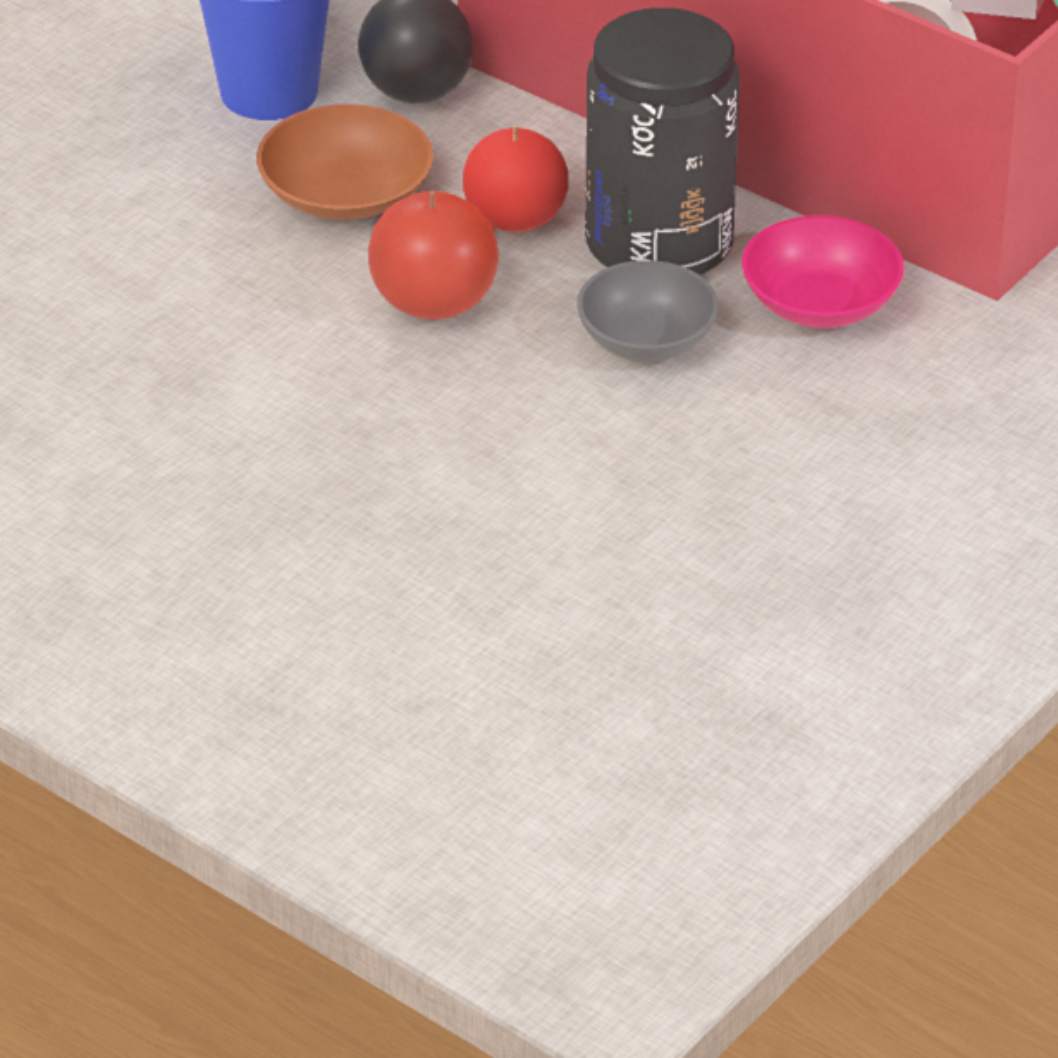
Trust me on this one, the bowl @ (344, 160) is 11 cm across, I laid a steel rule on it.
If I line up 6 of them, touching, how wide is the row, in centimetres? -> That would be 66 cm.
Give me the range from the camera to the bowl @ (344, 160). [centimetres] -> It's 279 cm away.
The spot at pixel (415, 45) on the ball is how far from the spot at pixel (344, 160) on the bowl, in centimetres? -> It comes to 9 cm.
